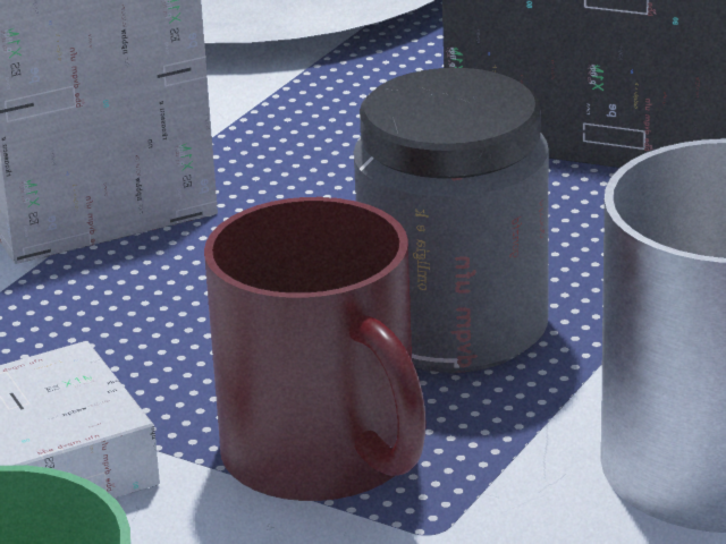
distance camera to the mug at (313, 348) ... 85.9 centimeters
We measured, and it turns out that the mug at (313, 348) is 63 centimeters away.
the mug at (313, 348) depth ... 63 centimeters
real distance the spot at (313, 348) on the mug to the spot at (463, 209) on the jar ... 7.1 centimeters
